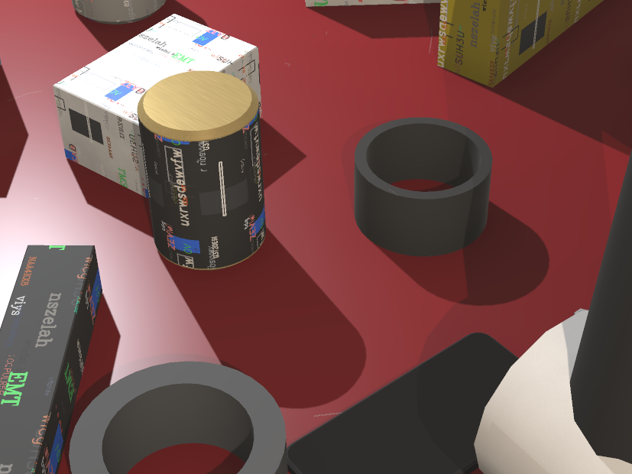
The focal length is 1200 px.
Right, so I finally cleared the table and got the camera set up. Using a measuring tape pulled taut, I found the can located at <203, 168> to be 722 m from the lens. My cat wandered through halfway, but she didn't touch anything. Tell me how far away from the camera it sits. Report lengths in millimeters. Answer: I think there's been a mix-up: it looks like 722 millimeters, not 722 m.
